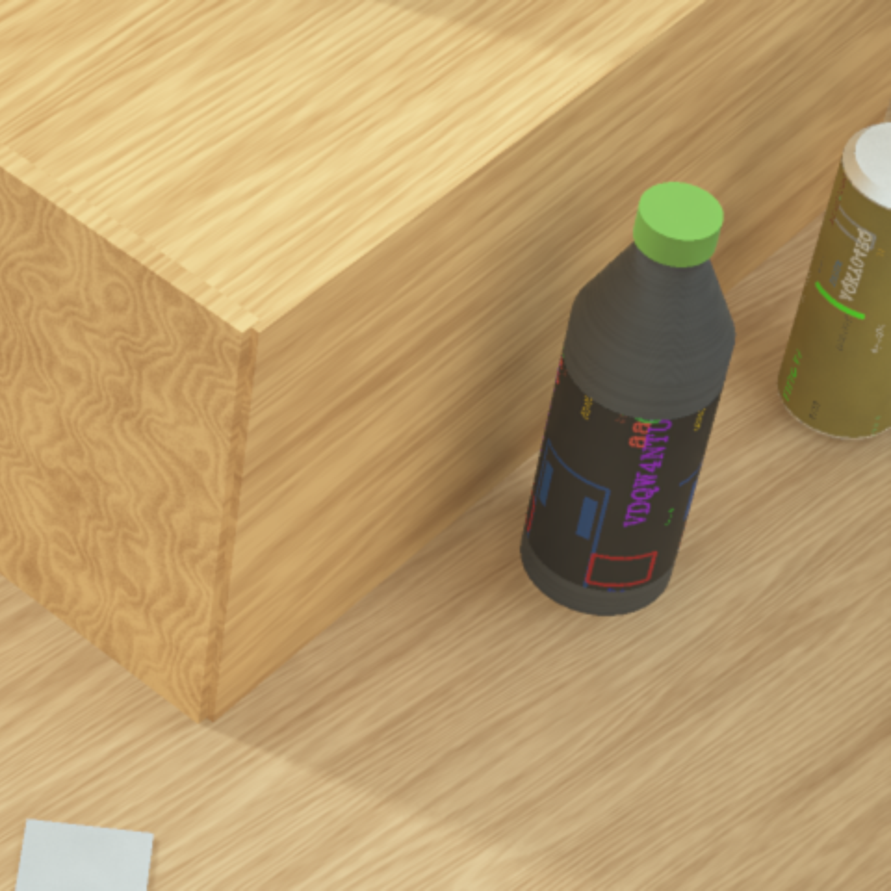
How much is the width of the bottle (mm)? 59 millimetres
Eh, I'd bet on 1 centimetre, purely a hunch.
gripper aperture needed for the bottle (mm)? 59 millimetres
